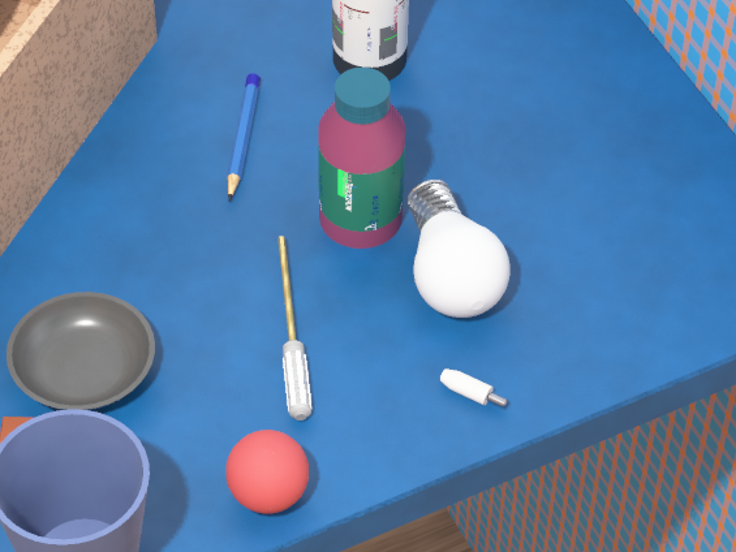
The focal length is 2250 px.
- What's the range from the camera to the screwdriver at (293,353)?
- about 47.9 in
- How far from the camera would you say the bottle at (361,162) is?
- about 48.1 in
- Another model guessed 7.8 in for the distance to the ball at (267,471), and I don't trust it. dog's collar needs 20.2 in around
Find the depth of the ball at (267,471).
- about 44.7 in
